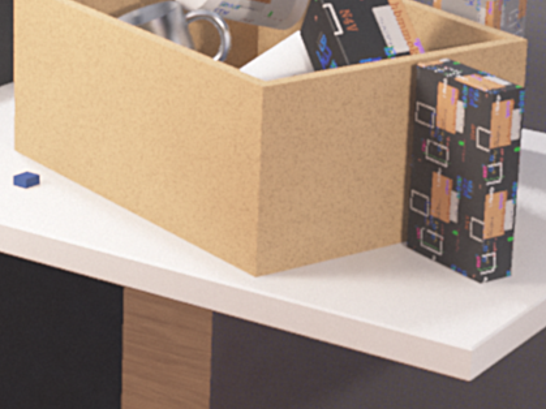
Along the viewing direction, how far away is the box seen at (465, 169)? About 1.9 meters.
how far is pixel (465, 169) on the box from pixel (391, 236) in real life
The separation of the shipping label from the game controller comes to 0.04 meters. About 0.12 meters.
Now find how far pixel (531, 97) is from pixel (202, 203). About 0.75 meters.
